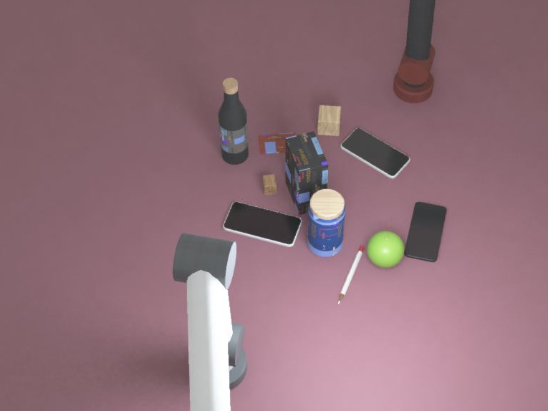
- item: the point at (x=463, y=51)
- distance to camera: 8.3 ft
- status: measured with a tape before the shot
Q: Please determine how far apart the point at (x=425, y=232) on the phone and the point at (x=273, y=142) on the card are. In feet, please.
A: Around 1.3 ft
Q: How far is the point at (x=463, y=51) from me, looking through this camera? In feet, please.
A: 8.3 ft
